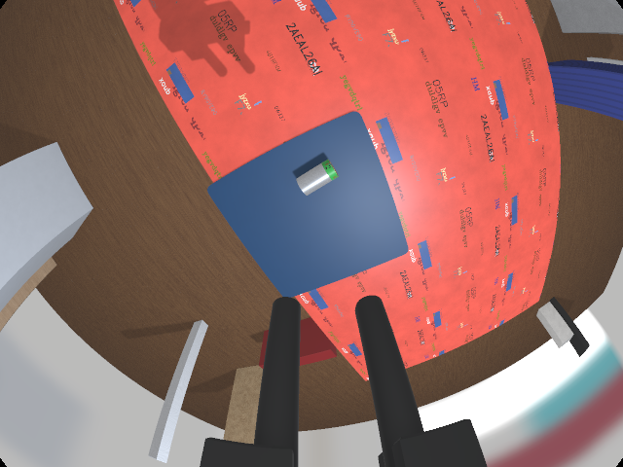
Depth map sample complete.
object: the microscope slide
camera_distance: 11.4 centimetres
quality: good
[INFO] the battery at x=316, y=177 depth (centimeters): 36.3
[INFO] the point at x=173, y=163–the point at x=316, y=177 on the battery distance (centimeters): 111.2
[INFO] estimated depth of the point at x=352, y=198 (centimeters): 41.5
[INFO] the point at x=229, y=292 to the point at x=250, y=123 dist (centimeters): 144.7
